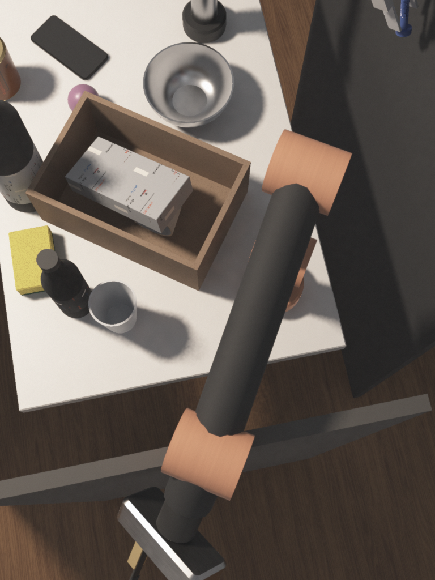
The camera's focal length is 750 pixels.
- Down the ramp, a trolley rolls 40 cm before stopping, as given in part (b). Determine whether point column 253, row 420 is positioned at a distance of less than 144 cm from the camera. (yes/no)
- No.
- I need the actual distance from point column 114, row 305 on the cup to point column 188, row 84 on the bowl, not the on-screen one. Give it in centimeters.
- 43 cm.
